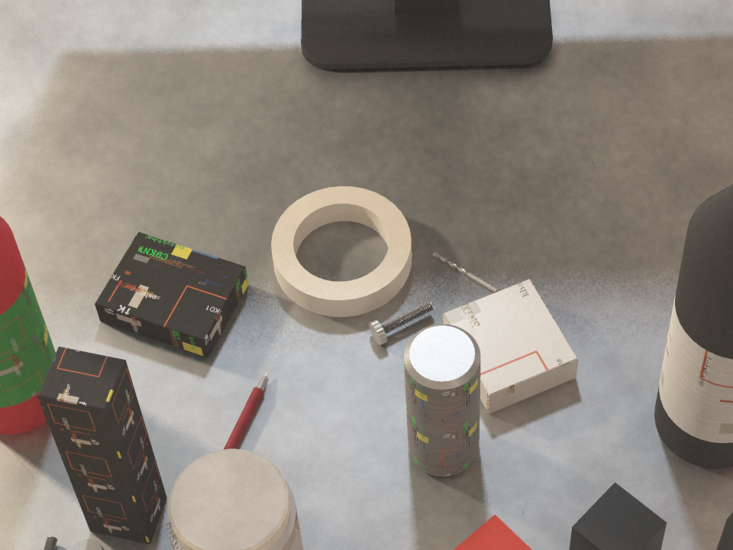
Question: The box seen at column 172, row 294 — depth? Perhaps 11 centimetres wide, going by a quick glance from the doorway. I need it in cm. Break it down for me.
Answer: Actual size ~ 9.8 cm
Edge pixels: (113, 273), (231, 313)
Apparent size = sqrt((231 - 113)**2 + (313 - 273)**2) = 125 px
Focal length ~ 1760 px
Distance from the camera = focal length * actual size / apparent size = 1760 * 9.8 / 125 = 138.0 cm
